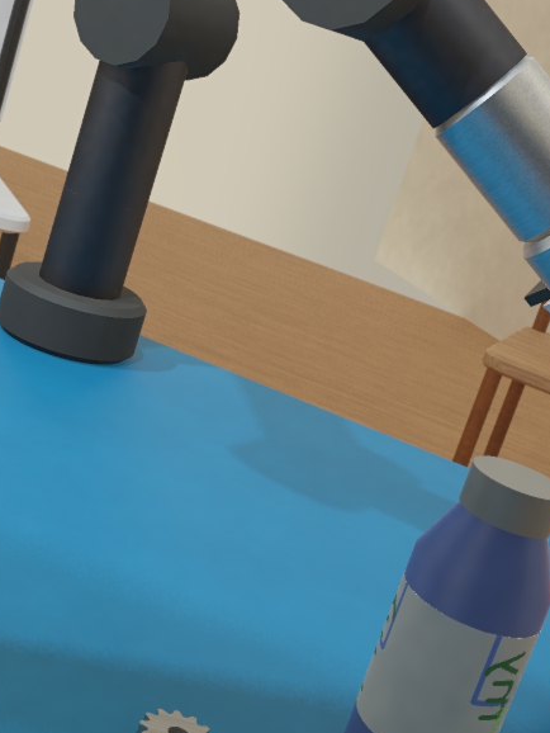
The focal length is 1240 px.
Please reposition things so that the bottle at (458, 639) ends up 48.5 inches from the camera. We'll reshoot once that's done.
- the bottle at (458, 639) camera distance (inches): 15.1
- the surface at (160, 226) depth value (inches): 190.5
